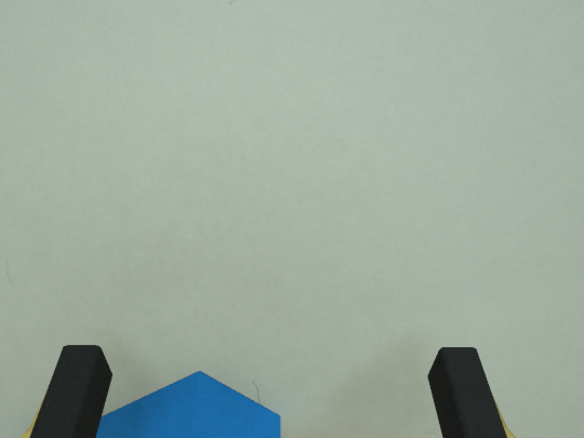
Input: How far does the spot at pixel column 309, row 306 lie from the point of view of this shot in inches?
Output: 5.3 in
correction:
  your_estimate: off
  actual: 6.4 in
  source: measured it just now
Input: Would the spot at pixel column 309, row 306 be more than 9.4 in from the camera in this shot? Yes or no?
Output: No
